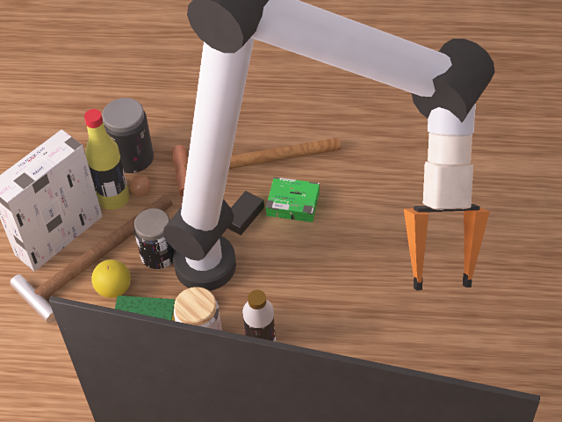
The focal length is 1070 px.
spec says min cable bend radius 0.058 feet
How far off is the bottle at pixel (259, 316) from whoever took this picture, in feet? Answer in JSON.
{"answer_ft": 5.7}
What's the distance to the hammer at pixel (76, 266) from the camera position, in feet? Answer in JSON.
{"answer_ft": 6.3}
